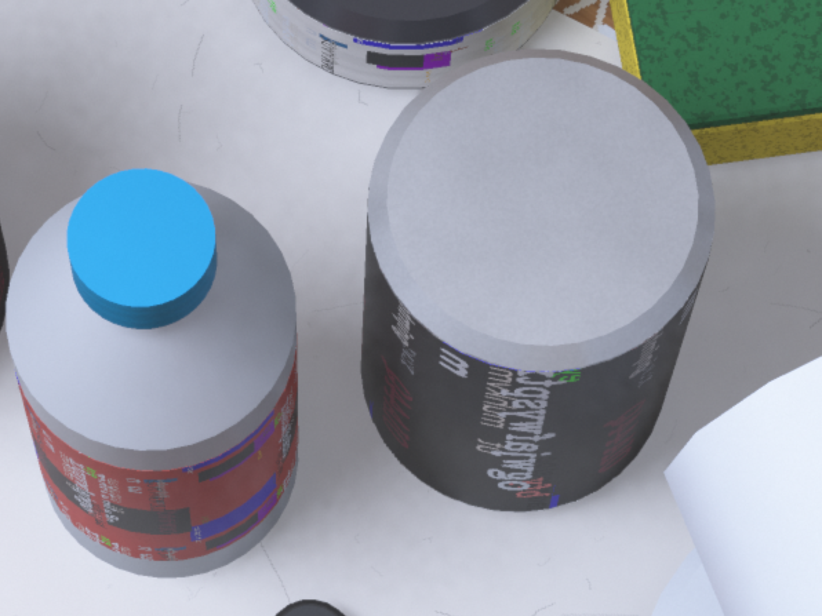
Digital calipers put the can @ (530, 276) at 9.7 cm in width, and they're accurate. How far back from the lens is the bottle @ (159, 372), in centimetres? 90.2 cm from the camera.
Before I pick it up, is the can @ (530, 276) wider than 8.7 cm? Yes
